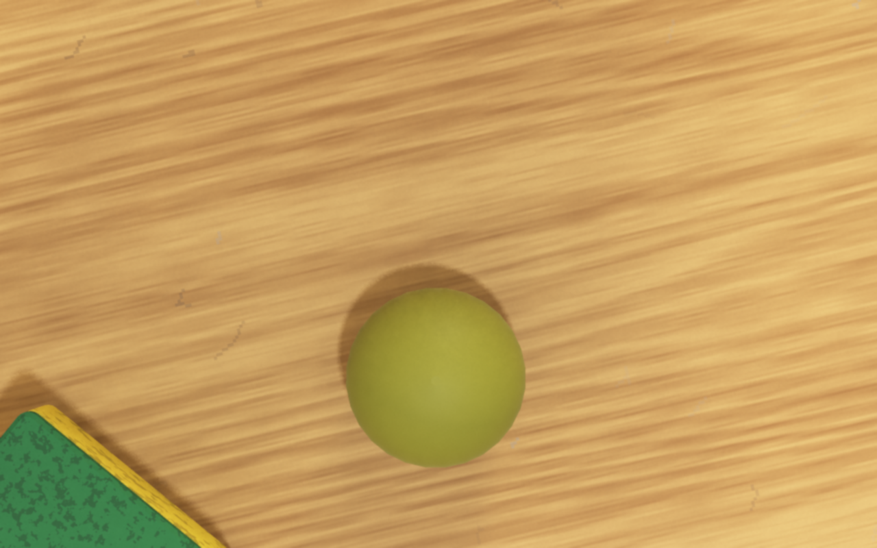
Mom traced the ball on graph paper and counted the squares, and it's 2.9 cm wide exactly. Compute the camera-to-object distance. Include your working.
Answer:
Actual span ≈ 2.9 cm (as stated)
Opposite edges: (346, 377), (525, 377)
Span in the image = 525 - 346 = 179 px
Focal length ≈ 2950 px
Depth = focal length × actual span / span in the image = 2950 × 2.9 / 179 = 47.8 cm
